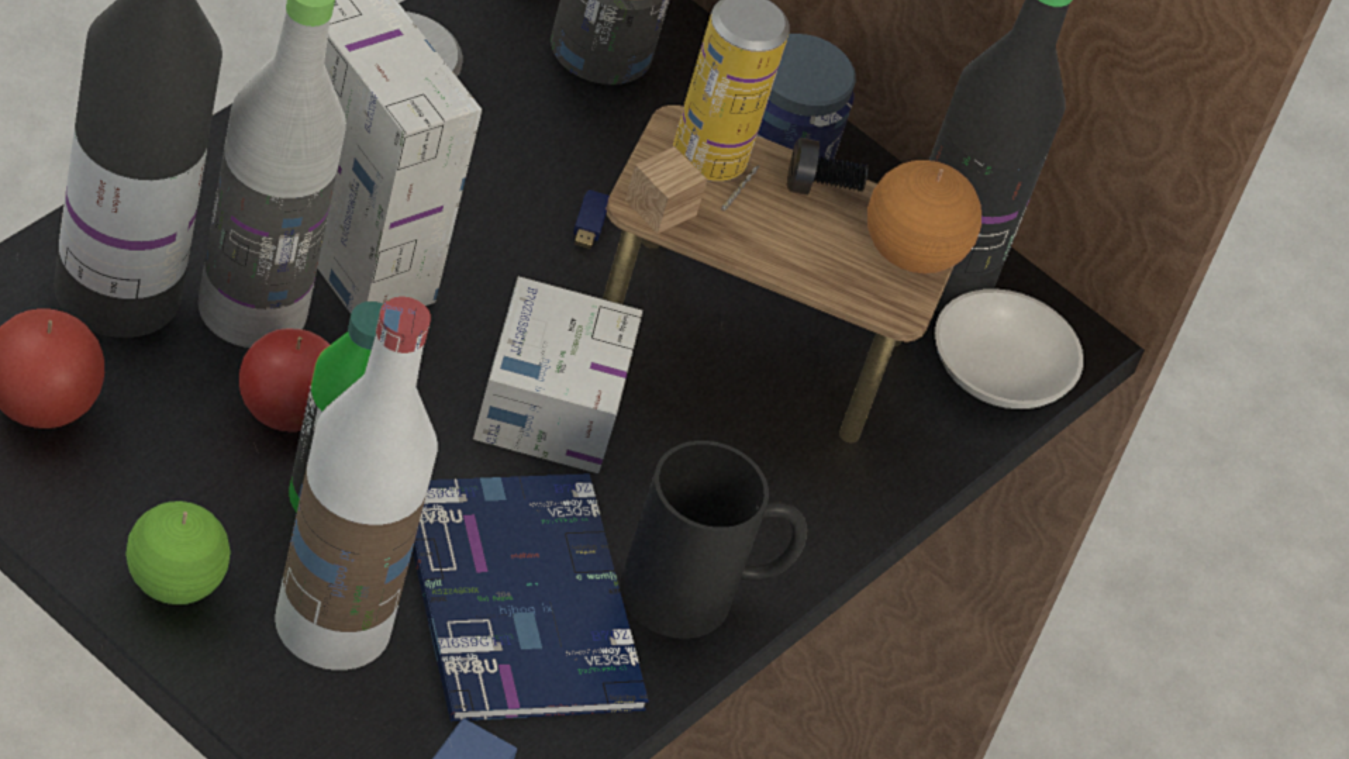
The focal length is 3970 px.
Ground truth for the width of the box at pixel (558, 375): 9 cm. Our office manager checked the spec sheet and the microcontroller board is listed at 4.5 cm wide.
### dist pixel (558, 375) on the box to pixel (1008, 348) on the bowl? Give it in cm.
38 cm

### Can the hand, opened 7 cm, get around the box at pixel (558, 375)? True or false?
False

